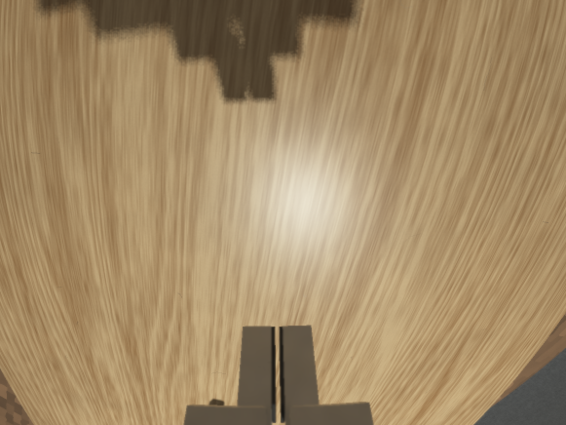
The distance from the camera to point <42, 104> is 14.1cm.
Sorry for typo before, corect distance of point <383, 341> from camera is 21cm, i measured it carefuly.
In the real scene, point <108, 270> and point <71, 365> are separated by 10.3cm, point to point.
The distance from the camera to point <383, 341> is 21cm.
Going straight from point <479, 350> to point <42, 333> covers 28.6cm.
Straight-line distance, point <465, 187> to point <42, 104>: 18.7cm.
